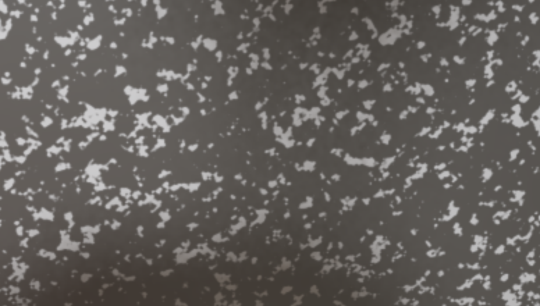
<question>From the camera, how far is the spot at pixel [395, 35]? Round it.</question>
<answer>29 centimeters</answer>
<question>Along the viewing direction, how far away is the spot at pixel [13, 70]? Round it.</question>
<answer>27 centimeters</answer>
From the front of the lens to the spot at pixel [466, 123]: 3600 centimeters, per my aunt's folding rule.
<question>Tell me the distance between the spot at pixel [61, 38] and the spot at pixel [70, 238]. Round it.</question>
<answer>6 centimeters</answer>
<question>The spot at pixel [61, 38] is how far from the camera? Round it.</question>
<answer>27 centimeters</answer>
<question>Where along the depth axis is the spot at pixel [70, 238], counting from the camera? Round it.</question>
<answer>29 centimeters</answer>
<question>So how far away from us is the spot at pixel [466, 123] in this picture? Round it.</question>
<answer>I think there's been a mix-up: it looks like 31 centimeters, not 3600 centimeters.</answer>
